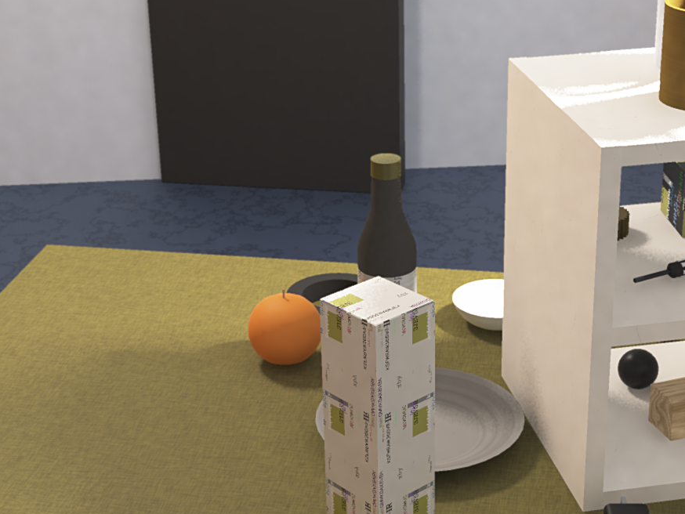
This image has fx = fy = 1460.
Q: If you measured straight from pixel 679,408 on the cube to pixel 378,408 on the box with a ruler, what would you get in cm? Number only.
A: 32.3
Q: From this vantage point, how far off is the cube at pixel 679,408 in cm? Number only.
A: 134.2
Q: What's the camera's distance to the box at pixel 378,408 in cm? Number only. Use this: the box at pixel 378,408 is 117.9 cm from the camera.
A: 117.9
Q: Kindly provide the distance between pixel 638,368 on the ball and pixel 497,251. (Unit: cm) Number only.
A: 273.2
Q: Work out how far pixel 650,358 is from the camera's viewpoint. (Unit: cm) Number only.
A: 142.4
